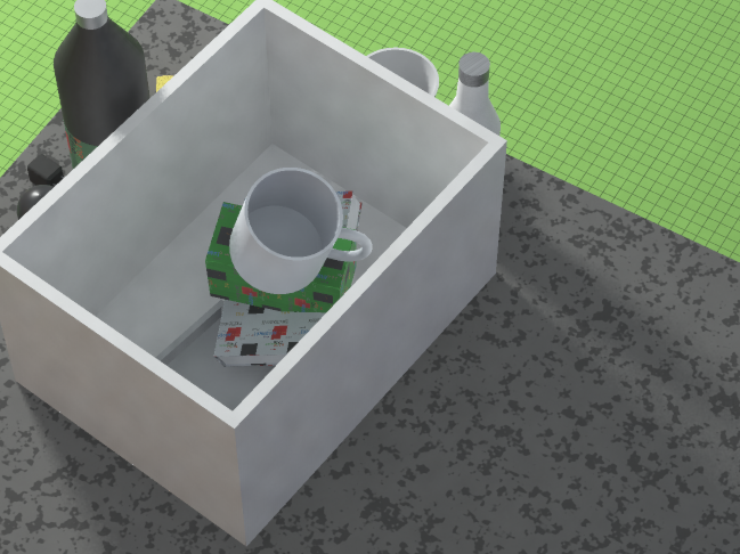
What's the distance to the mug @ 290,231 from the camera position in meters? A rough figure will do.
2 metres.
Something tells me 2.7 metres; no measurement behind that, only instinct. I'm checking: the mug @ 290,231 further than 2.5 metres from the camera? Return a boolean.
False
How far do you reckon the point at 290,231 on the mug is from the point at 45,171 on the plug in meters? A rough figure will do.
0.3 metres.
